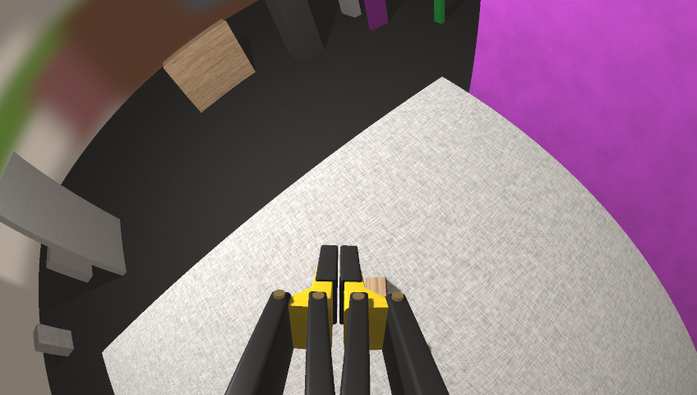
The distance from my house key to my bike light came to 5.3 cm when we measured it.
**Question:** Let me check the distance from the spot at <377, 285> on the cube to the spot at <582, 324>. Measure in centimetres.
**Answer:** 31.5 cm

